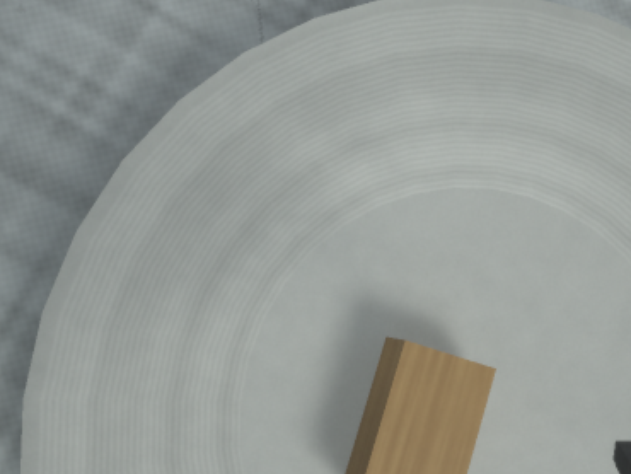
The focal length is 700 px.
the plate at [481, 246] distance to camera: 176 millimeters.
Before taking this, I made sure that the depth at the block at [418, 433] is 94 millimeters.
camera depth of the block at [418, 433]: 94 millimeters.
